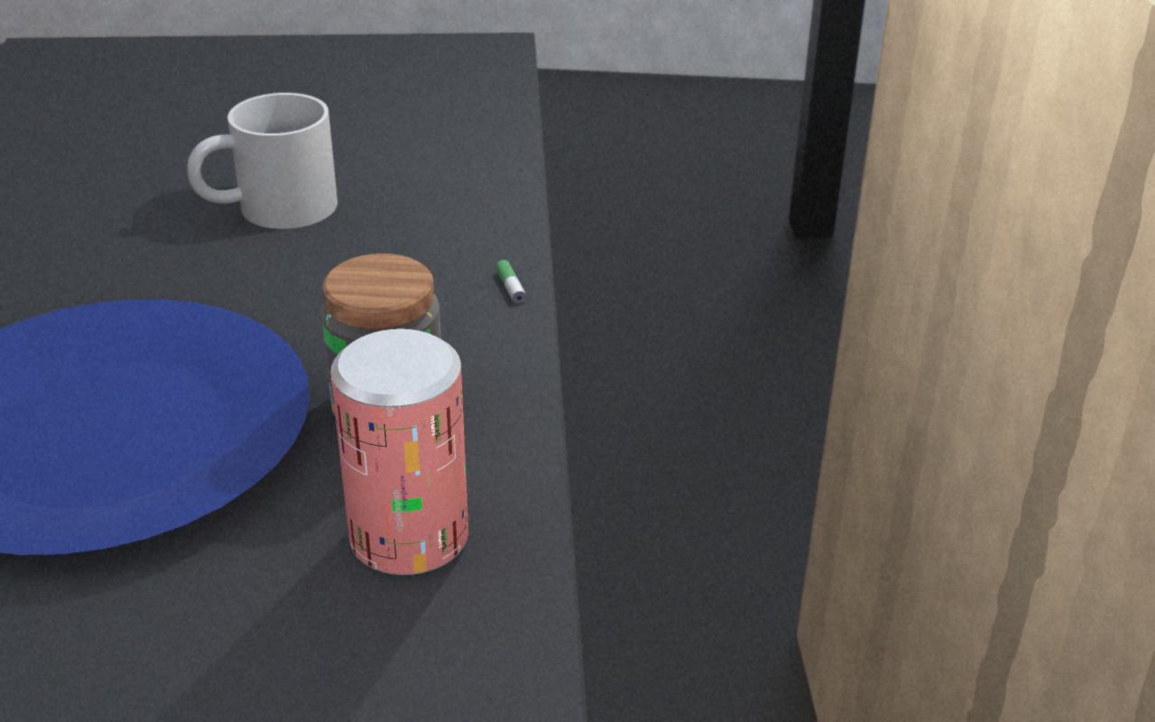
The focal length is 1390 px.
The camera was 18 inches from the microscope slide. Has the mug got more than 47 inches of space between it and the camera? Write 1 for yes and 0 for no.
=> 0
